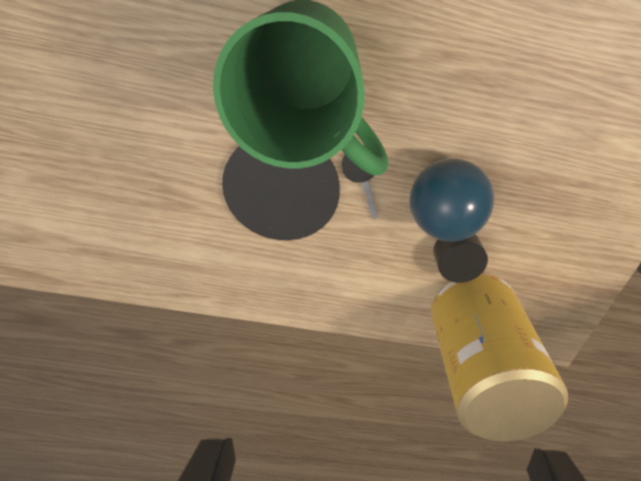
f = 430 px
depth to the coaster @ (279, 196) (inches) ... 12.6
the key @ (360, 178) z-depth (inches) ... 12.2
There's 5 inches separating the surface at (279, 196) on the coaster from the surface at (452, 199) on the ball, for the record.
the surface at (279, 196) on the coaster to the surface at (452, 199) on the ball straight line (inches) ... 5
